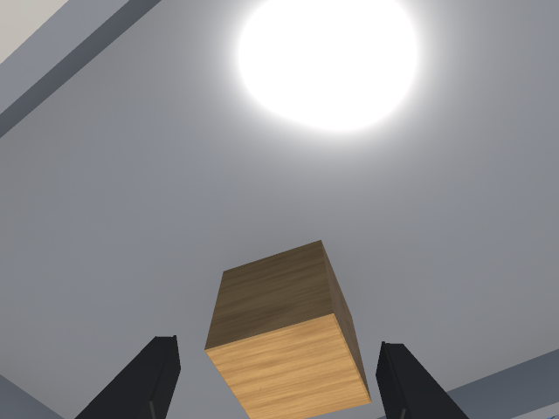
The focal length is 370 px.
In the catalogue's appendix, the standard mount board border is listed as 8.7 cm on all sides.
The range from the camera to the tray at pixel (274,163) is 11.7 cm.
